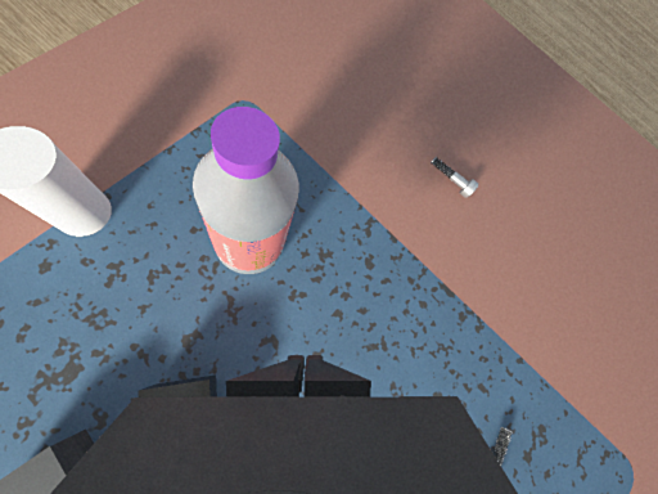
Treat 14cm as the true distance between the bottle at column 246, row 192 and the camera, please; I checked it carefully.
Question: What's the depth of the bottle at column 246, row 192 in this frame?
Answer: 14cm

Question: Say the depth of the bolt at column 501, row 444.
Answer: 23.8cm

